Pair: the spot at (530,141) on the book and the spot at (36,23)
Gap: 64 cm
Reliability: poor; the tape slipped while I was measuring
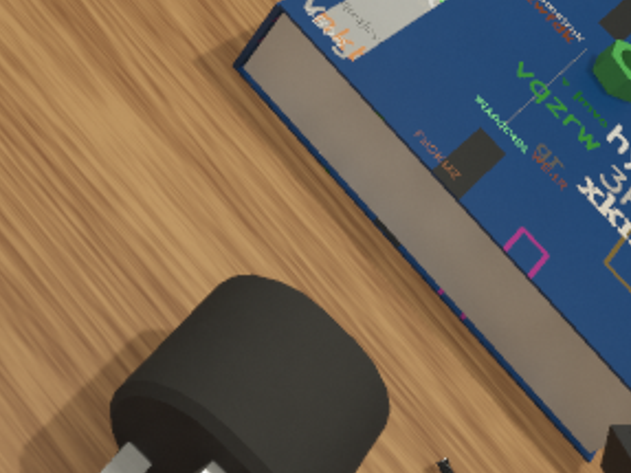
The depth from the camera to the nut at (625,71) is 28 cm.
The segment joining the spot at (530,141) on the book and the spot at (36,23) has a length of 14 cm.
